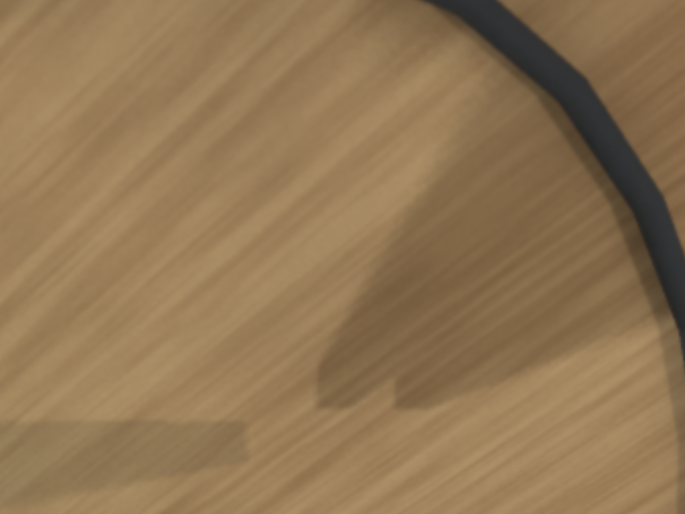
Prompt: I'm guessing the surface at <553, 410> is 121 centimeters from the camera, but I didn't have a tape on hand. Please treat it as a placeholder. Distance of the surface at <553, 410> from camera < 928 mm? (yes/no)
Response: yes

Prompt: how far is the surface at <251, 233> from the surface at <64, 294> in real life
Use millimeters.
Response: 25 mm

